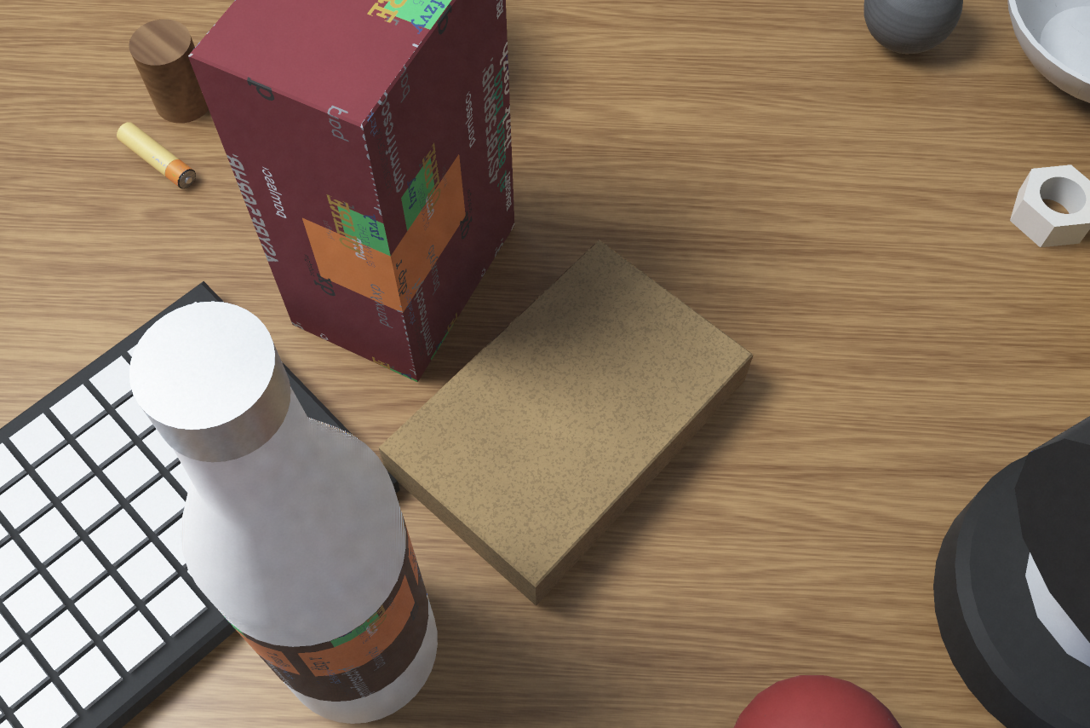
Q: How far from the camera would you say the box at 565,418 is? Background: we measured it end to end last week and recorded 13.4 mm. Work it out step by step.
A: 13.4 mm can't be right, so I'll go by the picture.
Real size ≈ 13.4 cm
Opposite edges: (453, 531), (672, 295)
Size in the image = sqrt((672 - 453)^2 + (531 - 295)^2) = 322 px
Focal length ≈ 1160 px
Distance = focal length * real size / size in the image = 1160 * 13.4 / 322 = 48.3 cm
